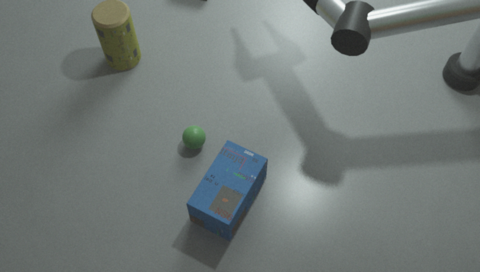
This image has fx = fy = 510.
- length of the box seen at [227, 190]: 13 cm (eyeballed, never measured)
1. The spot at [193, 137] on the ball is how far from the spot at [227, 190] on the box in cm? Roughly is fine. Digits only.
13
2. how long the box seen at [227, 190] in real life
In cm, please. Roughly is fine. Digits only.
14
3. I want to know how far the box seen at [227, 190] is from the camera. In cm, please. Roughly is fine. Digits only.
76
